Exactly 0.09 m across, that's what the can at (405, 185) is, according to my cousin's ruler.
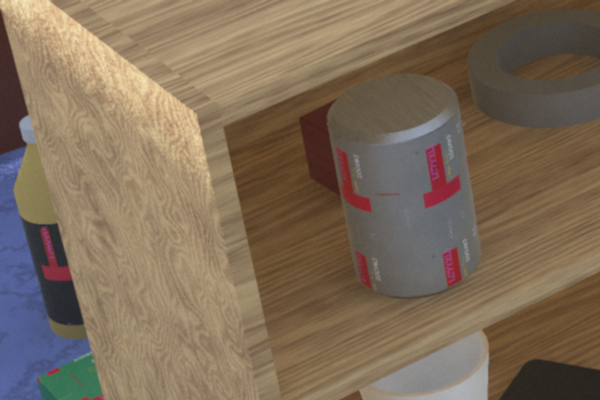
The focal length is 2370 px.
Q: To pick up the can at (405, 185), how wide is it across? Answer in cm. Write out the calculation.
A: Physical span ≈ 9.0 cm (as stated)
So the width is 9.0 cm.
